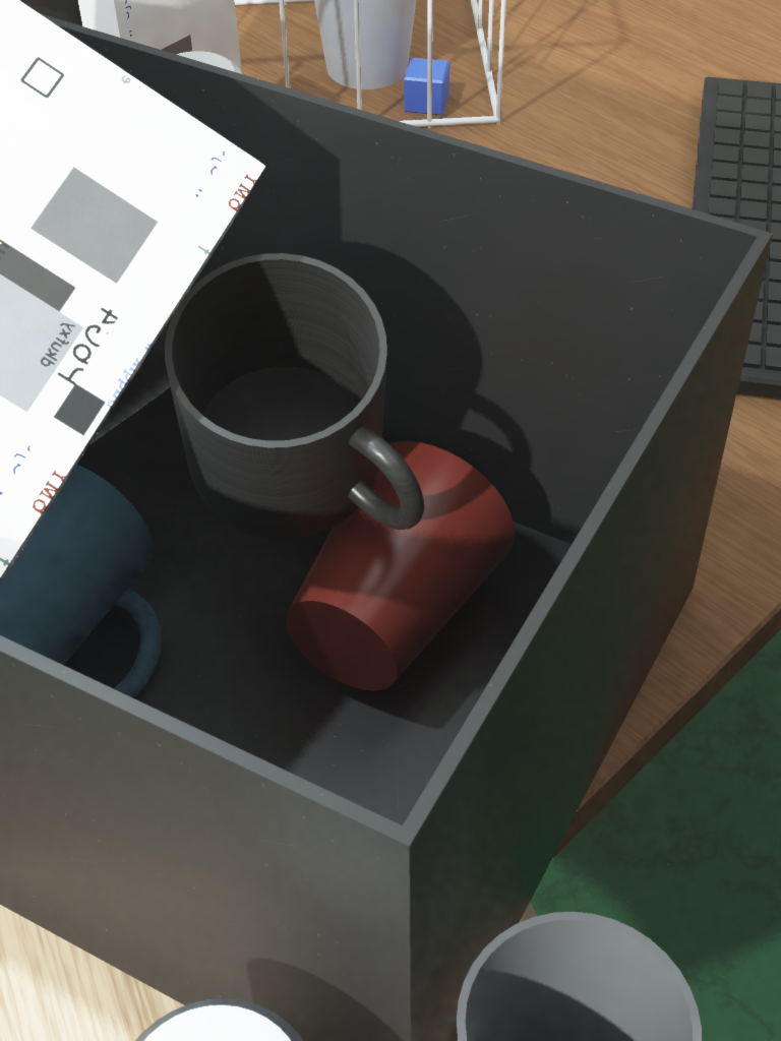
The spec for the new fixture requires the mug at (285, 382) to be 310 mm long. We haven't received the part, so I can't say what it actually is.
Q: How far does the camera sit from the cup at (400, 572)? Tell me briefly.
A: 656 mm from the camera.
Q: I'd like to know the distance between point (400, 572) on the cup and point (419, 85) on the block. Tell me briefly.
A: Looks like 469 mm.
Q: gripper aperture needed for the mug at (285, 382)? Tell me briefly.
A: About 88 mm.
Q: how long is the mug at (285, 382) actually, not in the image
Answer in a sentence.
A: I'd say 128 mm.
